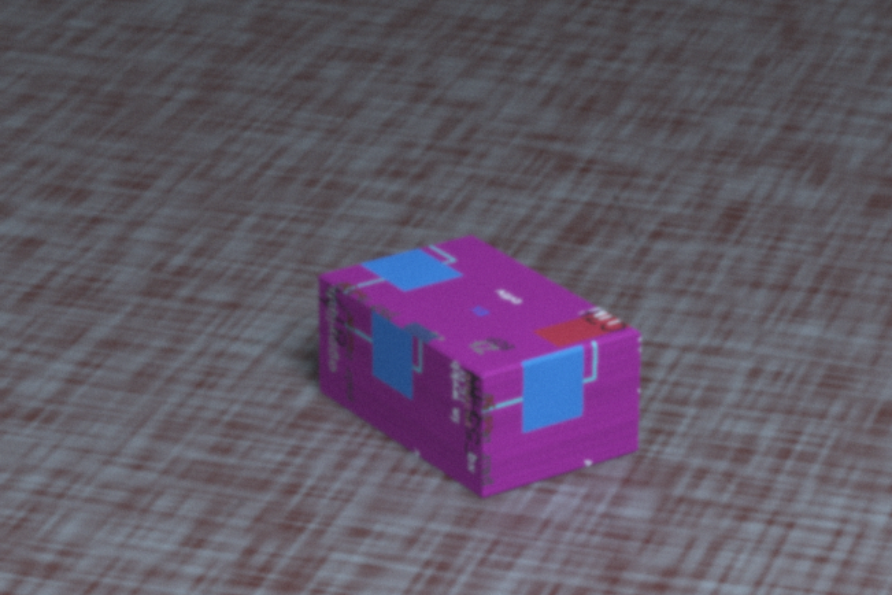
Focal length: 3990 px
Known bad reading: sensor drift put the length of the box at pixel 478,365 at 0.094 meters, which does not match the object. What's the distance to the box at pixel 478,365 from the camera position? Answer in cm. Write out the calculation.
Real size ≈ 8.1 cm
Opposite edges: (320, 276), (628, 454)
Apparent size = √((628 - 320)² + (454 - 276)²) = 356 px
Depth = focal length · real size / apparent size = 3990 · 8.1 / 356 = 90.8 cm
